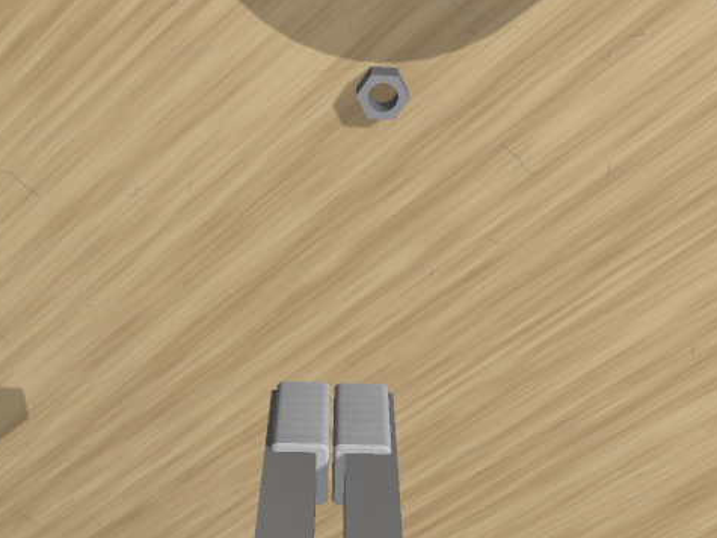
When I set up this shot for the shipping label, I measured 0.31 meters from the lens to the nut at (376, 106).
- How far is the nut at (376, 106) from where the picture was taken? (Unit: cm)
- The depth is 31cm.
